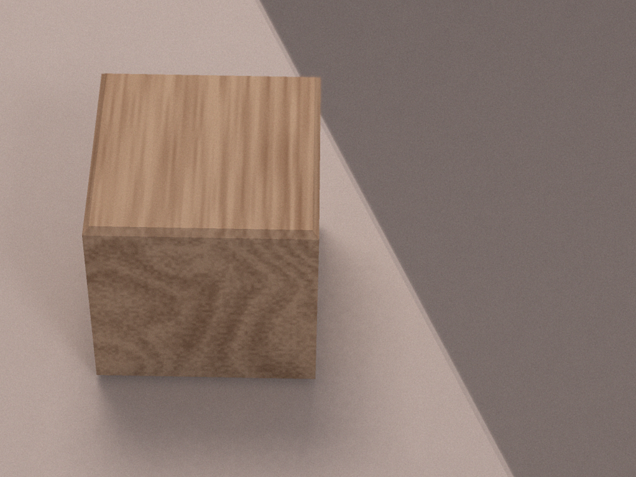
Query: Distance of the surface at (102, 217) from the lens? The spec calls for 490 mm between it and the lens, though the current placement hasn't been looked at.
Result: Roughly 405 mm
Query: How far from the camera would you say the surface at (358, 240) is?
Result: Roughly 468 mm
